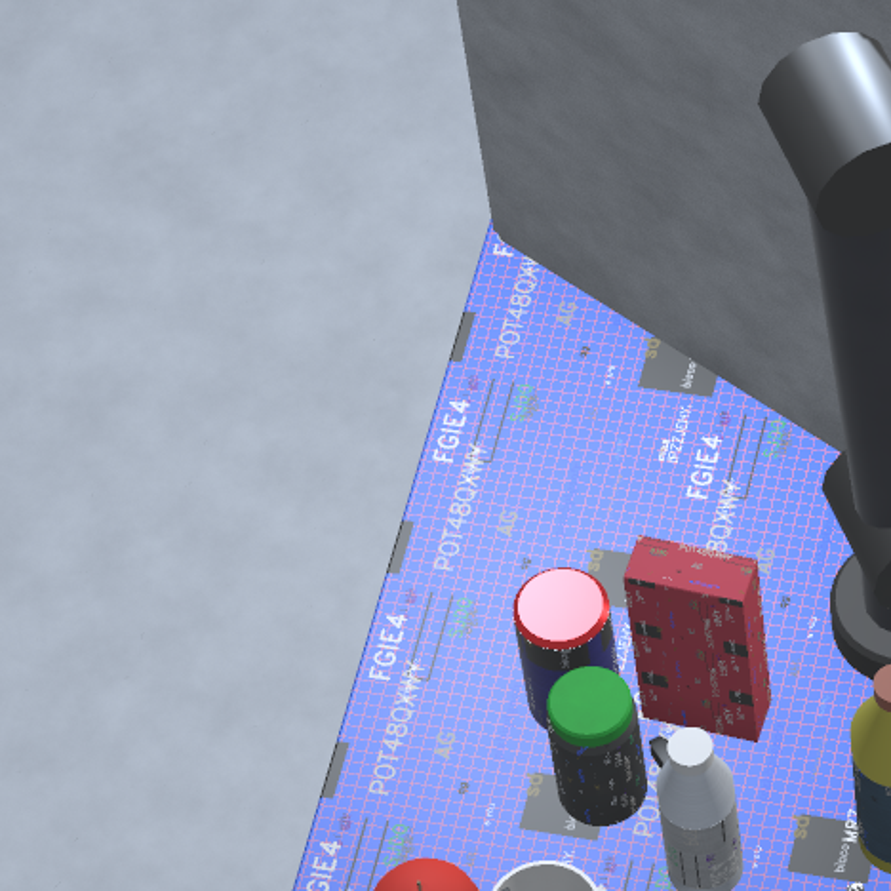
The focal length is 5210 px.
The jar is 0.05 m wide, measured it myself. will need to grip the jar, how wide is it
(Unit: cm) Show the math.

True span ~ 5.0 cm (as stated)
Answer: 5.0 cm
